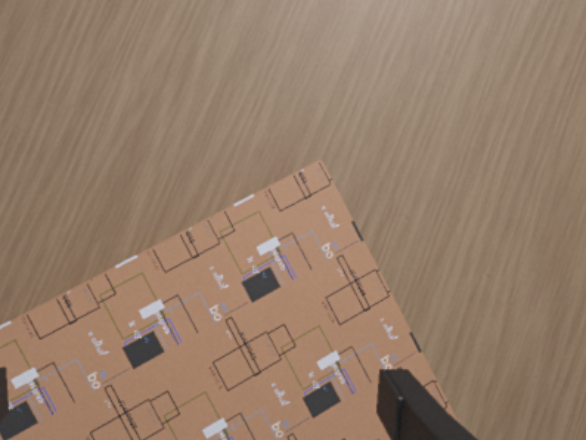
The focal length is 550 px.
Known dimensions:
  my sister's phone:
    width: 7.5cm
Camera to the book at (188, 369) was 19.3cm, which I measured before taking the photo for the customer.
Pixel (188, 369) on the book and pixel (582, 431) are 17.6cm apart.
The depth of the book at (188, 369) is 19.3cm.
